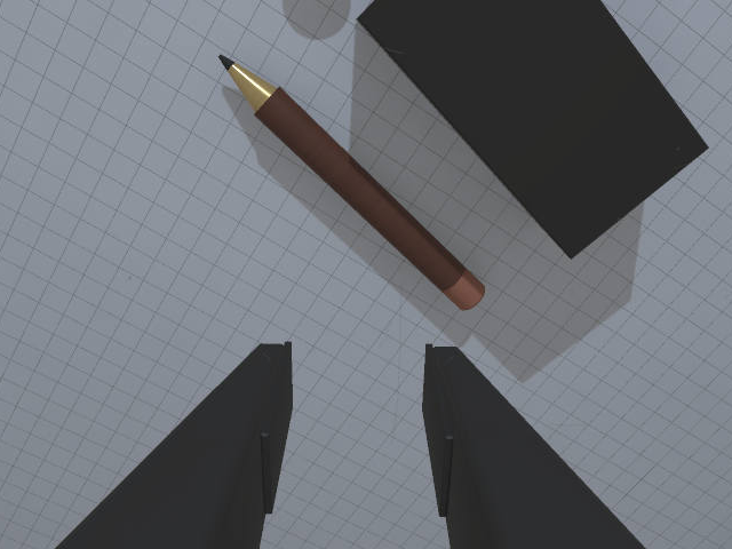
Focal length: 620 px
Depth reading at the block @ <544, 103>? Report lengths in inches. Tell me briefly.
Around 7.7 in.
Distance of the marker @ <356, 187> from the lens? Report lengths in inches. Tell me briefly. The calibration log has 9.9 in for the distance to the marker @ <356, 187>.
From what you told me, 9.9 in.
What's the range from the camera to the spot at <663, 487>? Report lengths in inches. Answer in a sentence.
It's 13.2 in away.
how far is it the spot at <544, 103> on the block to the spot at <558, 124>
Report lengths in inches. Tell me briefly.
0.4 in
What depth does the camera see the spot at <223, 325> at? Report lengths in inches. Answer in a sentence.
The camera is 11.4 in from the spot at <223, 325>.
